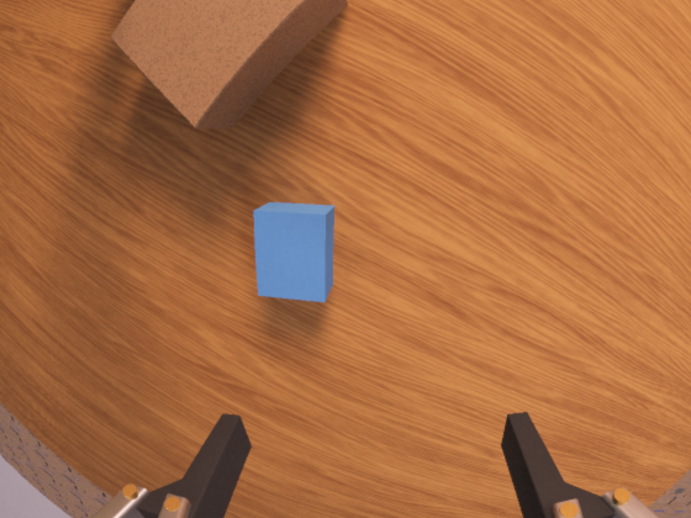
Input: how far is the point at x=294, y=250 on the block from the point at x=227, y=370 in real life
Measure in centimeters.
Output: 12.5cm.
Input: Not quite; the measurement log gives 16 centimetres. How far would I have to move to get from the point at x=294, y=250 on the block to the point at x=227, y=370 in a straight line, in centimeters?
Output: 16cm.
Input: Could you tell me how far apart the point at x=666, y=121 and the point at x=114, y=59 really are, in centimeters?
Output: 46.4cm.
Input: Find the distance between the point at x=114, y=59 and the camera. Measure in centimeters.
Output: 24cm.
